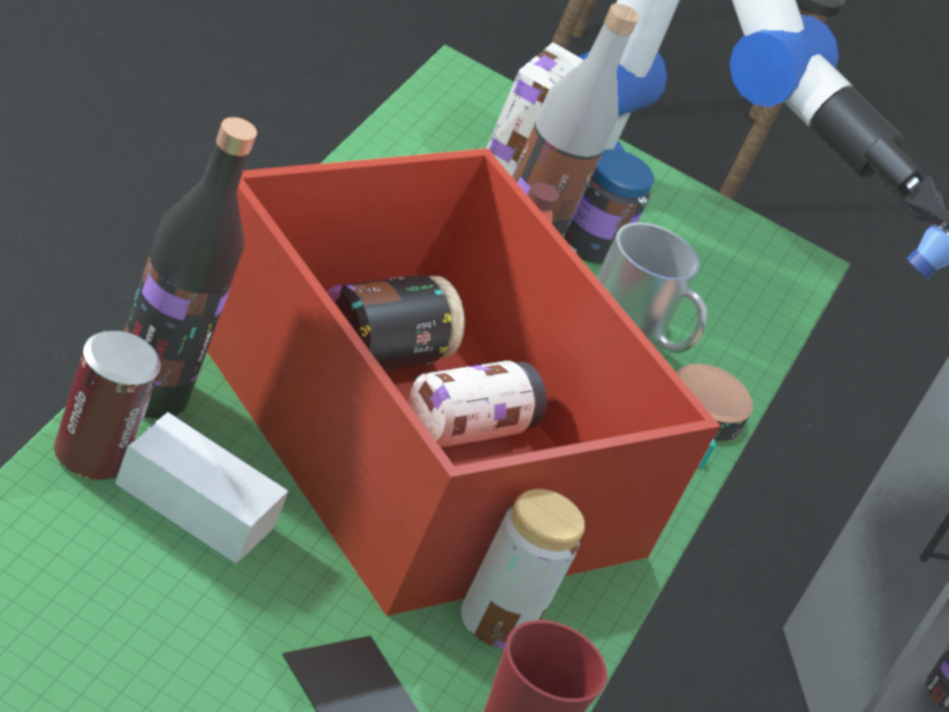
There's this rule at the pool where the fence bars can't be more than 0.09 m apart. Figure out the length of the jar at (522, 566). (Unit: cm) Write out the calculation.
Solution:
Depth: about 206.6 cm
Endpoints: (486, 643), (560, 494)
Span in pixels = sqrt((560 - 486)^2 + (643 - 494)^2) = 166 px
Focal length: about 2420 px
Actual span = depth * span in pixels / focal length = 206.6 * 166 / 2420 = 14.2 cm
